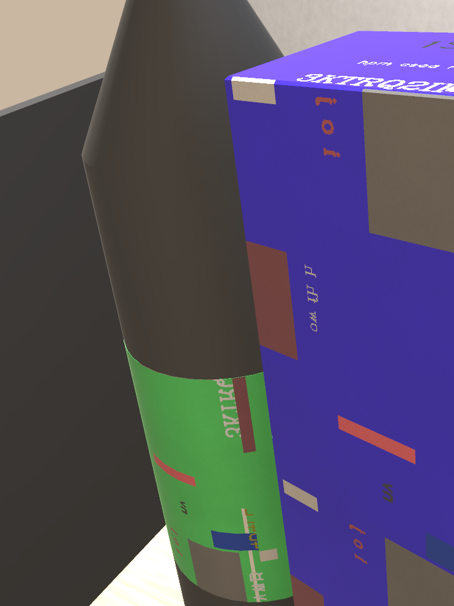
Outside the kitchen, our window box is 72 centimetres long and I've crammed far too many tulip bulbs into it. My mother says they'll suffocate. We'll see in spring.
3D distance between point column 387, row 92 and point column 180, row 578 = 26.7 centimetres
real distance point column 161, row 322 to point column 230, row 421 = 4.6 centimetres
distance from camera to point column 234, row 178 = 24.2 centimetres
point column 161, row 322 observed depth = 27.1 centimetres
